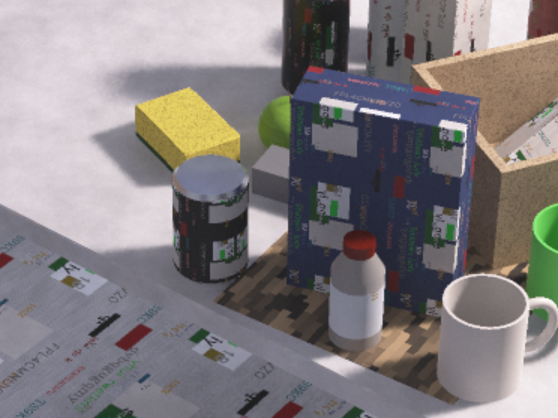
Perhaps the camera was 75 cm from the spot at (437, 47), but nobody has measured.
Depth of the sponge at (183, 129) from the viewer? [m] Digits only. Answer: 2.21
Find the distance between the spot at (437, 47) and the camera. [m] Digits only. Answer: 2.23
